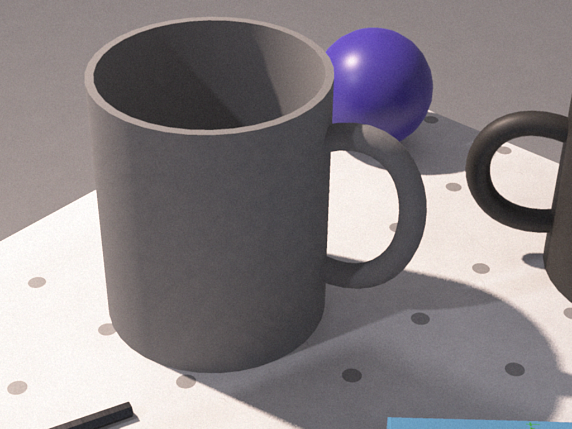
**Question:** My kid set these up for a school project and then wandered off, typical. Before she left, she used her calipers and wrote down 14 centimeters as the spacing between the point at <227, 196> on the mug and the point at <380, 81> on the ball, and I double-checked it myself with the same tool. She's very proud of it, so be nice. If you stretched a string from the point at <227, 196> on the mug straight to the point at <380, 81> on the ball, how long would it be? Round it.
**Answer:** 14 centimeters

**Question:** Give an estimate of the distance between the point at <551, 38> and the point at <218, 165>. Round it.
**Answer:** approximately 219 centimeters

